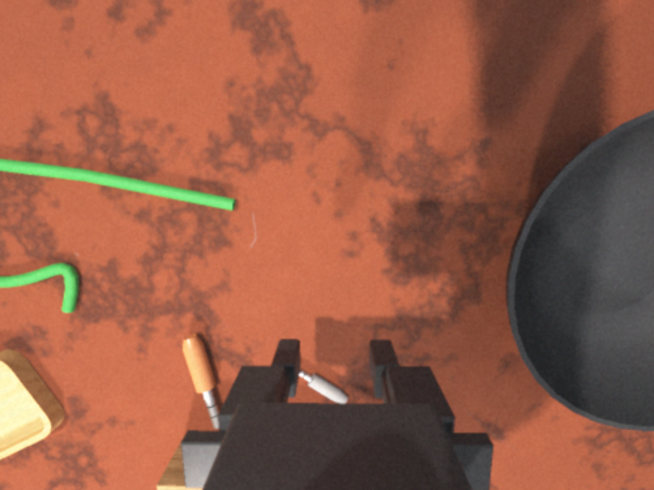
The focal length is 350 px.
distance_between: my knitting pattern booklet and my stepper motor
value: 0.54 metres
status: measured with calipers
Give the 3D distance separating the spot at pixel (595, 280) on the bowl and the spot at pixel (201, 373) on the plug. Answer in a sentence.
It comes to 0.251 metres.

